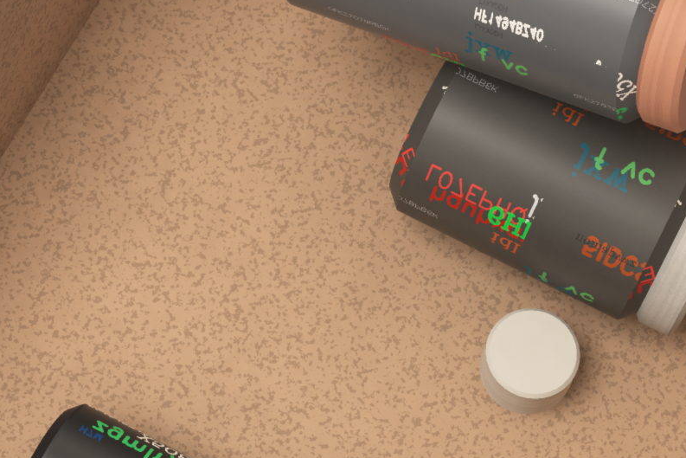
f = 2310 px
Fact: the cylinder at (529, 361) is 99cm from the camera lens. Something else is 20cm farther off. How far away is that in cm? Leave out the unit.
119
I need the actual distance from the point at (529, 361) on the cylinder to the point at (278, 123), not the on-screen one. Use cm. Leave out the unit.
16.4
